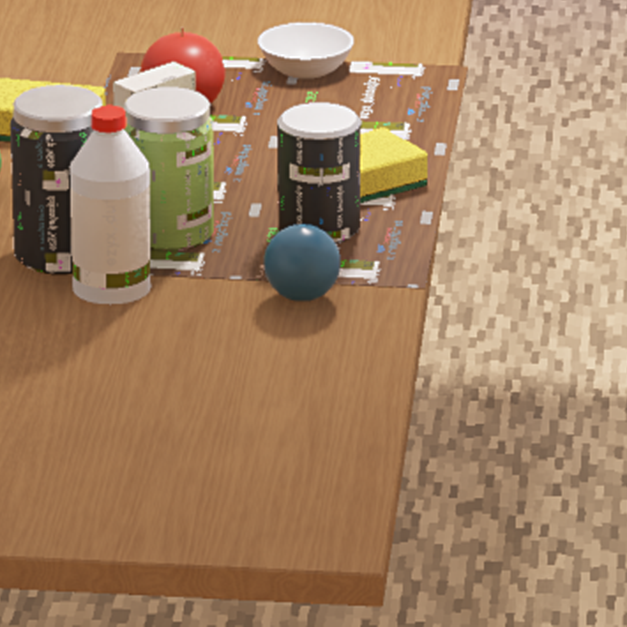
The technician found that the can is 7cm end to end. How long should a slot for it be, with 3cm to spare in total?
10cm
